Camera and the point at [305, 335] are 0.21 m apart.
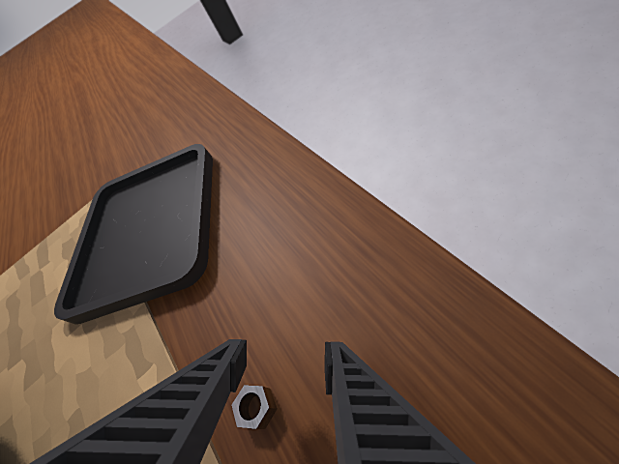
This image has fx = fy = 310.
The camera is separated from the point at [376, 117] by 2.157 m.
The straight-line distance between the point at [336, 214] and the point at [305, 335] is 0.099 m.
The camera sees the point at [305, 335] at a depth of 0.21 m.
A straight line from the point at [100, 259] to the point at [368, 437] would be 0.321 m long.
